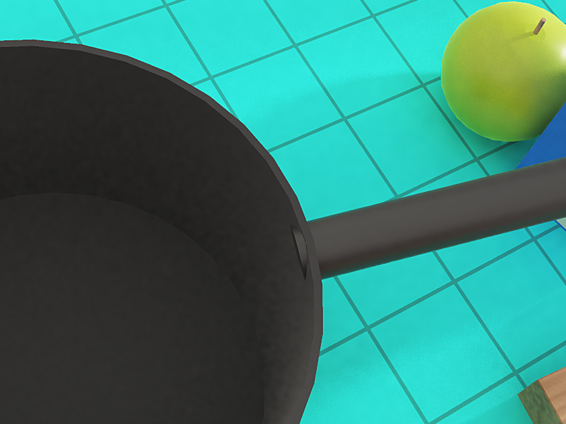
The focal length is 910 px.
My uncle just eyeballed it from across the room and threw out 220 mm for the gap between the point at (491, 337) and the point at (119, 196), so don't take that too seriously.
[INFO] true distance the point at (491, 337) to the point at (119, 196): 191 mm
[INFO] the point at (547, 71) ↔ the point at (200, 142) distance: 182 mm
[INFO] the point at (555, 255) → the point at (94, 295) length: 231 mm
